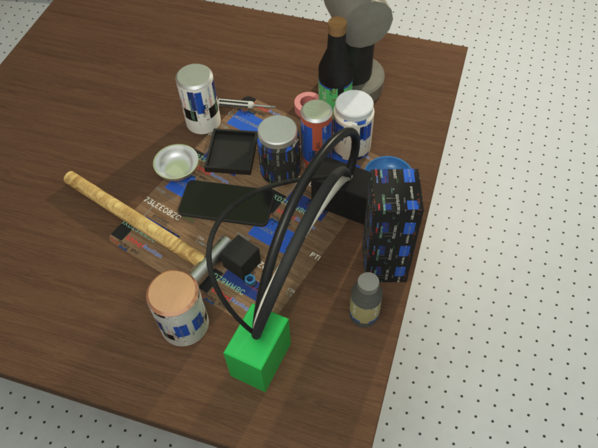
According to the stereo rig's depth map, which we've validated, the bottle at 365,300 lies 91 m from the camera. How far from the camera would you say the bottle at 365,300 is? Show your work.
91 m can't be right, so I'll go by the picture.
Physical size ~ 4.4 cm
Edges: (350, 298), (381, 301)
Size in the image = sqrt((381 - 350)**2 + (301 - 298)**2) = 31 px
Focal length ~ 630 px
Distance from the camera = focal length * physical size / size in the image = 630 * 4.4 / 31 = 89.4 cm
